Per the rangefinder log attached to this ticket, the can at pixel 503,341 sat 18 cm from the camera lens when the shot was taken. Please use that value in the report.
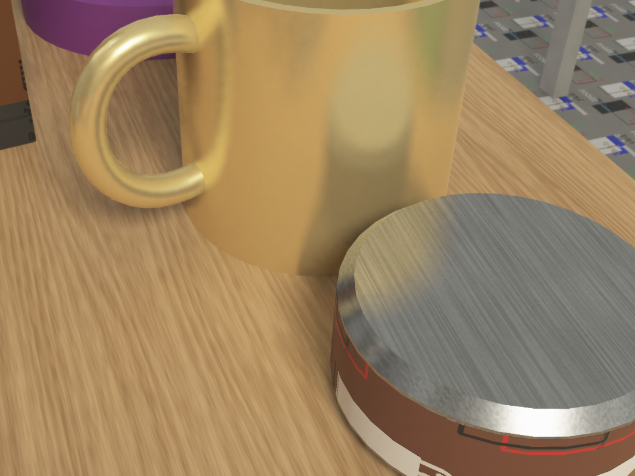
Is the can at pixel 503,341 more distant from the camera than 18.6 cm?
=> No.
